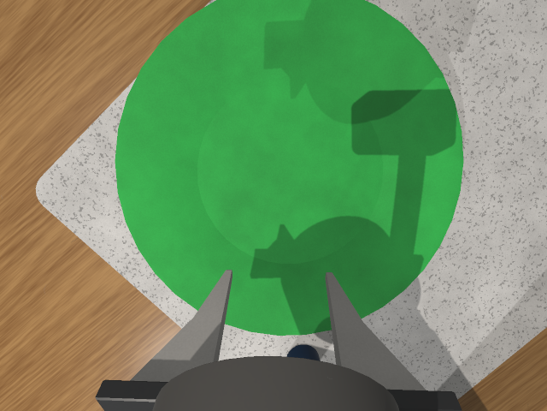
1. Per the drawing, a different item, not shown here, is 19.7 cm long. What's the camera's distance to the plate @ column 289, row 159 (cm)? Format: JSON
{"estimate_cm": 23.6}
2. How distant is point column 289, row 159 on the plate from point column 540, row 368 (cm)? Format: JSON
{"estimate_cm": 30.7}
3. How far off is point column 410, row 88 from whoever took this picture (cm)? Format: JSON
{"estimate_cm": 22.1}
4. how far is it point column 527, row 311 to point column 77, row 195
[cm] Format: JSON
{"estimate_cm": 39.6}
